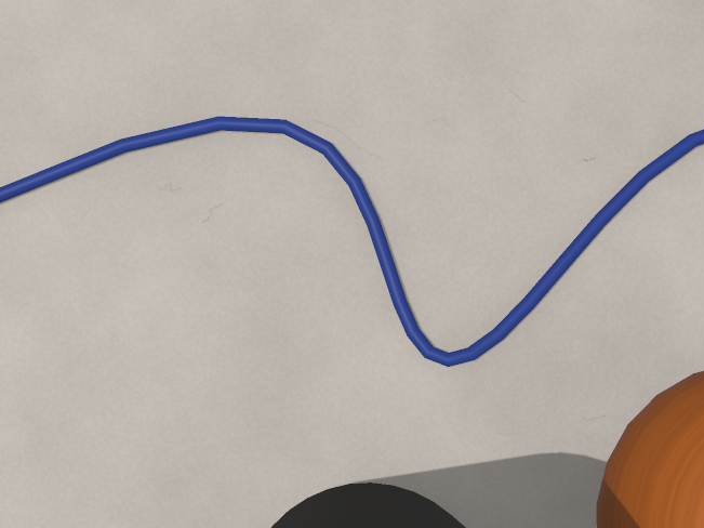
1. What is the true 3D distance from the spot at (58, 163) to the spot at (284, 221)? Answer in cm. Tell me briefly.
Approximately 5.1 cm.
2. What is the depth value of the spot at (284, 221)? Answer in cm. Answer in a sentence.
It's roughly 28.4 cm from the lens.
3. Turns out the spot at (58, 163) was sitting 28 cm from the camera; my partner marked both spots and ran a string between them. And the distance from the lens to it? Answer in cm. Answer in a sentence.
It's 28 cm away.
